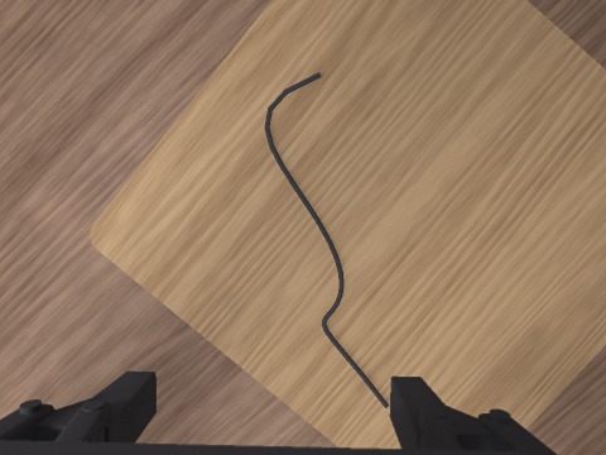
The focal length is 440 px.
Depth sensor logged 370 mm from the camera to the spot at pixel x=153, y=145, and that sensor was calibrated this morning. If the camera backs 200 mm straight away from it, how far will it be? 570 mm.
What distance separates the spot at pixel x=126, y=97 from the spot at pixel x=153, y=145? Roughly 45 mm.
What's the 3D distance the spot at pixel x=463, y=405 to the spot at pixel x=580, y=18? Roughly 337 mm.
